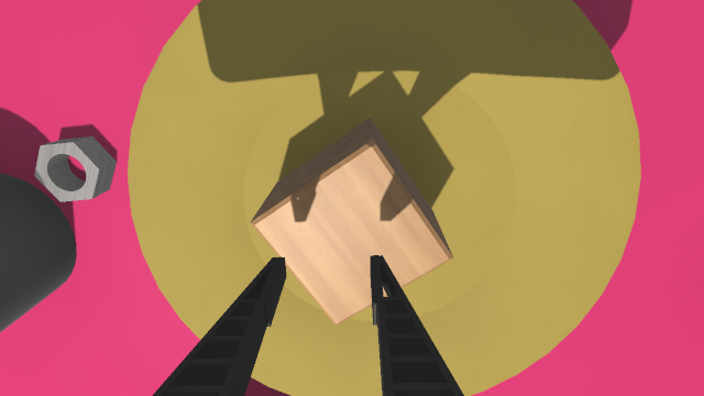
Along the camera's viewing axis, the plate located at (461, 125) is 7 inches out.
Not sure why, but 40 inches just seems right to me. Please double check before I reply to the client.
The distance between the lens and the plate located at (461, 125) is 7 inches.
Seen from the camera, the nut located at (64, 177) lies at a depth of 7 inches.
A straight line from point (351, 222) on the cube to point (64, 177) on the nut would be 6 inches long.
